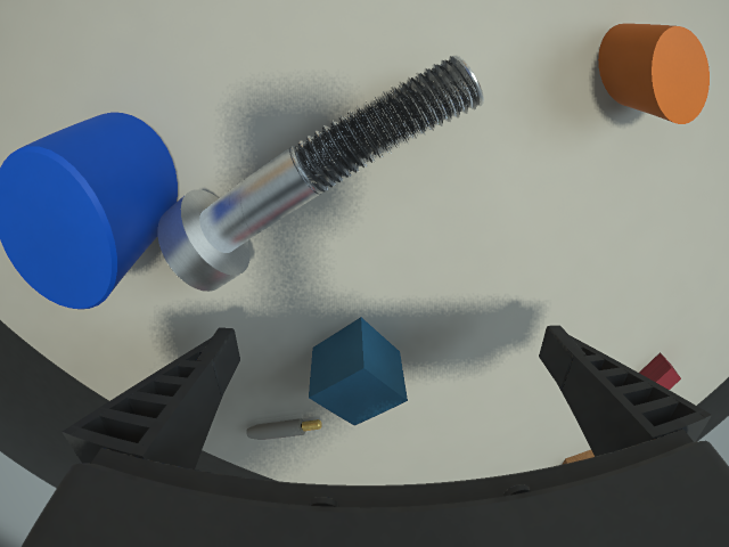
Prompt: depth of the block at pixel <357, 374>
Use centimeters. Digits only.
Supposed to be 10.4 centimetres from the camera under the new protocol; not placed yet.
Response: 12.1

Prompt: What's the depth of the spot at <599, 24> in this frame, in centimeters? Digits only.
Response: 7.9

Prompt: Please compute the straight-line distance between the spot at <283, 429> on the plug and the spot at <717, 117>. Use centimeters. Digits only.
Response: 27.2

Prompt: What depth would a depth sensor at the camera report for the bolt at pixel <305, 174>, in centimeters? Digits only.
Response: 8.6

